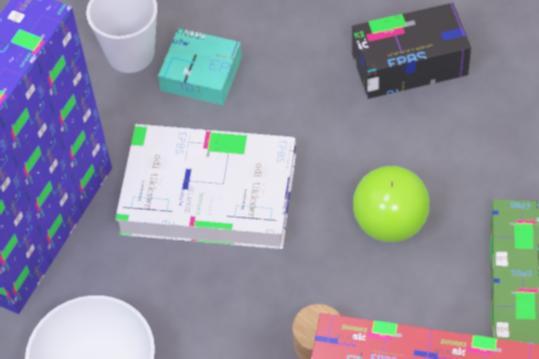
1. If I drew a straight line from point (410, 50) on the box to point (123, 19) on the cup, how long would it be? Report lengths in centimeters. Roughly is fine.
34
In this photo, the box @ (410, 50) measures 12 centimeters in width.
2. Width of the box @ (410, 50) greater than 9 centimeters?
yes
